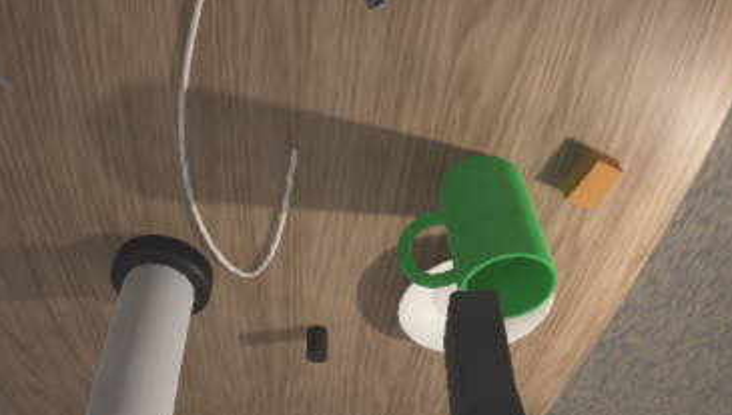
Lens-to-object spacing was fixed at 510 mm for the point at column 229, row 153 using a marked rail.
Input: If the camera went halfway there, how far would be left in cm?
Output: 25.5 centimeters
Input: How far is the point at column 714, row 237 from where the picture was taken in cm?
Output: 173 centimeters
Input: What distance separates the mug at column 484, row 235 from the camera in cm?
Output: 45 centimeters
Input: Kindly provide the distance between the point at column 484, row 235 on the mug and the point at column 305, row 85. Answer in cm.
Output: 19.1 centimeters
